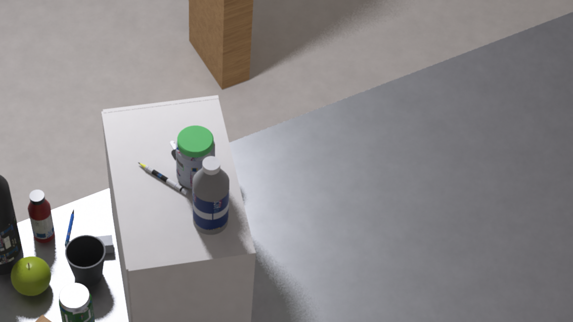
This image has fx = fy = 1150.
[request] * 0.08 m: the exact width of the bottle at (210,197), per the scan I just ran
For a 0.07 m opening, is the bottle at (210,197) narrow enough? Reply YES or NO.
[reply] NO
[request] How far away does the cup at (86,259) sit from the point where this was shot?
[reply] That's 3.14 m.
